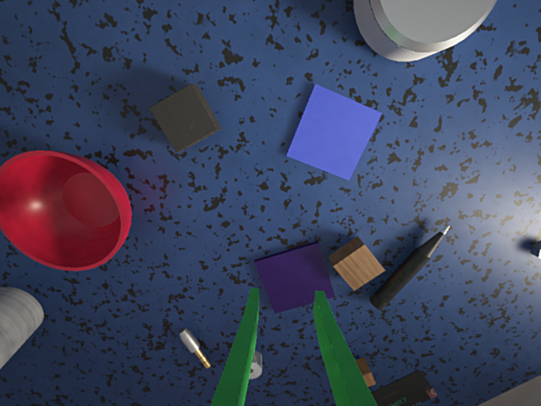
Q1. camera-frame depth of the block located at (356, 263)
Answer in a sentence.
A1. It's roughly 22.7 cm from the lens.

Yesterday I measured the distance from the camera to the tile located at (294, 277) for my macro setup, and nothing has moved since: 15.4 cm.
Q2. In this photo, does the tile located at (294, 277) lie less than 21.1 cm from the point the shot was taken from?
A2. yep

